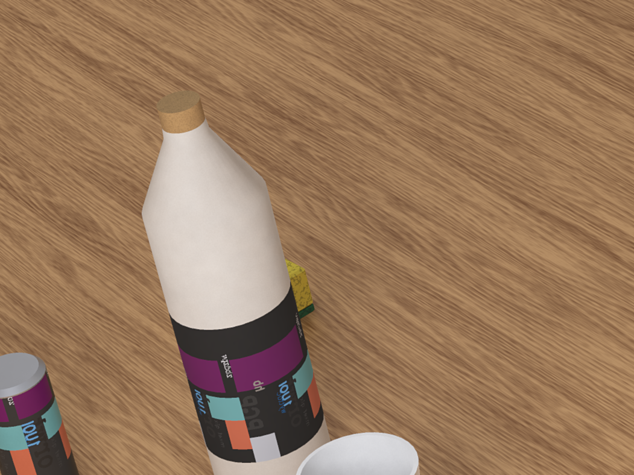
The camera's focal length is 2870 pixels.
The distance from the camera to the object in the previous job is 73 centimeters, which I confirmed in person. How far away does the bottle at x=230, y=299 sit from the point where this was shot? 196 centimeters.
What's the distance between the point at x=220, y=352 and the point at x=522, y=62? 65 centimeters.
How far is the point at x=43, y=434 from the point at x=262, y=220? 23 centimeters.
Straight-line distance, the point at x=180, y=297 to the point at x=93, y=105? 69 centimeters.
